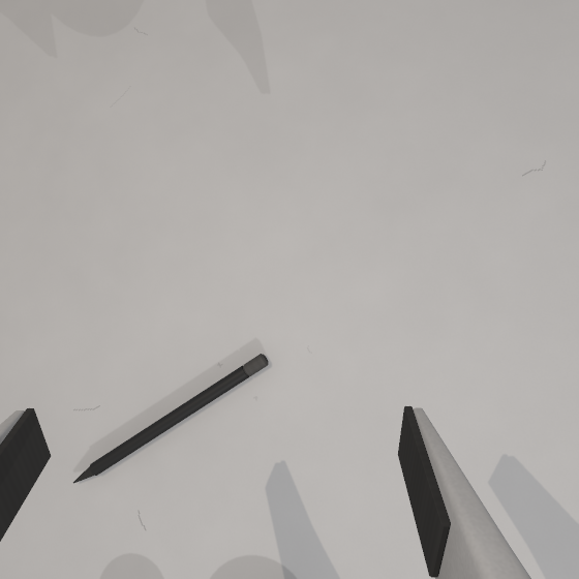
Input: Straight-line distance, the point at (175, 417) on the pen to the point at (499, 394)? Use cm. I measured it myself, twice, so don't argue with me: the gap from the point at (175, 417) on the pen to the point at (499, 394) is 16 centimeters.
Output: 16
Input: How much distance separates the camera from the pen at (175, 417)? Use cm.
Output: 23.7
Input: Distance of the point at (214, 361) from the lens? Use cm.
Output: 24.5
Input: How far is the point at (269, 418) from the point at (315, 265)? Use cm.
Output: 8.3
